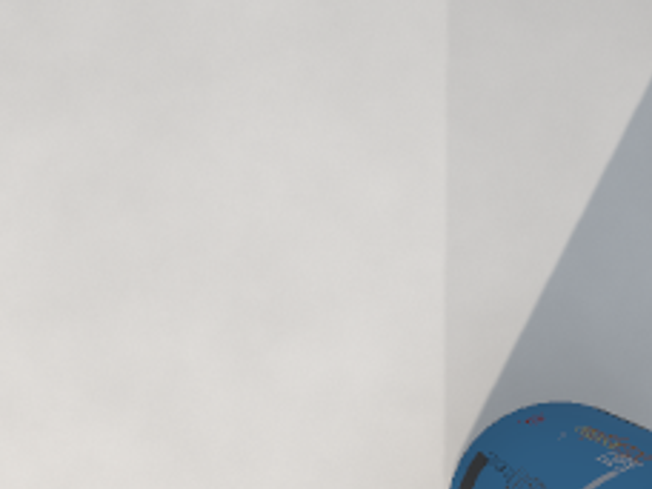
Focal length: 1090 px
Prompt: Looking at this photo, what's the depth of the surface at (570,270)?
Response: roughly 33.2 cm

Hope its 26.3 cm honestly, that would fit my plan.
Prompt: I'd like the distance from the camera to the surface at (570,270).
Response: roughly 33.2 cm

